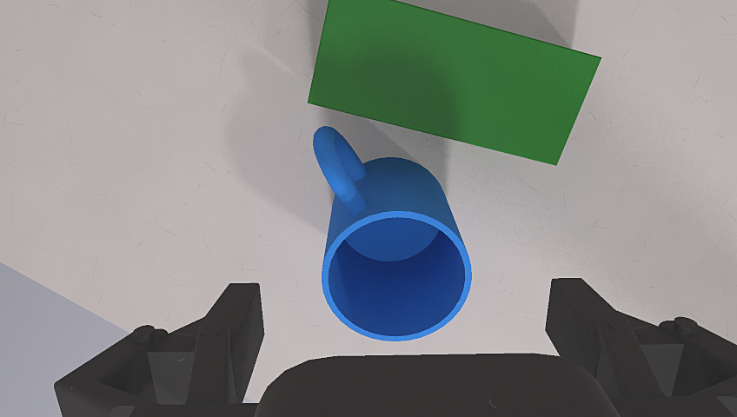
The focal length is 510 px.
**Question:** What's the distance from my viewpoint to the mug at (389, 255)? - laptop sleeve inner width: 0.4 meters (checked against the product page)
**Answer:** 0.308 meters.

